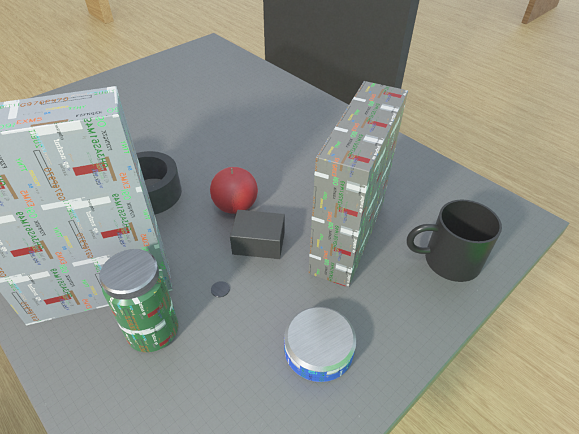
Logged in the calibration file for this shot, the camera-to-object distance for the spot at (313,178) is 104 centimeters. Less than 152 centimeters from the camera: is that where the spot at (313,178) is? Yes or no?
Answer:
yes
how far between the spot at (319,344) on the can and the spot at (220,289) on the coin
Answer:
~22.2 centimeters
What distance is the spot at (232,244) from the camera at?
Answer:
~85.5 centimeters
